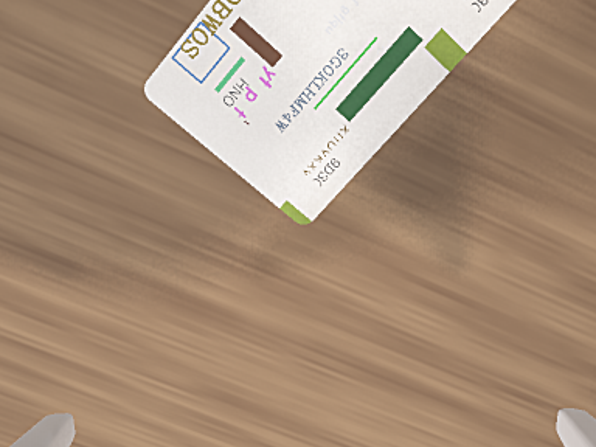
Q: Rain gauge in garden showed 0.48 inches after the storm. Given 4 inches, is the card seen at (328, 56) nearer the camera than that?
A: no
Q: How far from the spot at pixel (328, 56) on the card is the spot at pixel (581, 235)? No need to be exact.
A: Roughly 3 inches.
